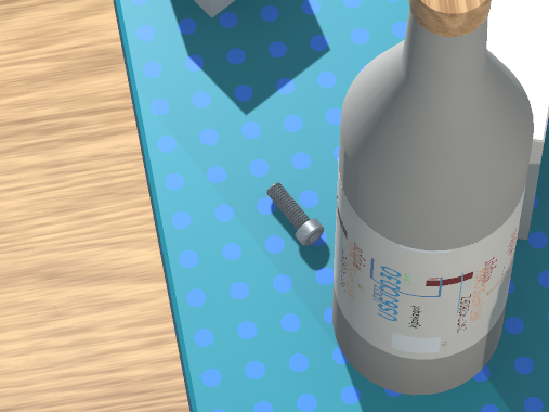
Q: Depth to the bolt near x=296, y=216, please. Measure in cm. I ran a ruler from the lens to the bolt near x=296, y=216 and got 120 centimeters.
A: 120
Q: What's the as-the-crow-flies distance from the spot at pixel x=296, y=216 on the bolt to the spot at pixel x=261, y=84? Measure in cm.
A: 6
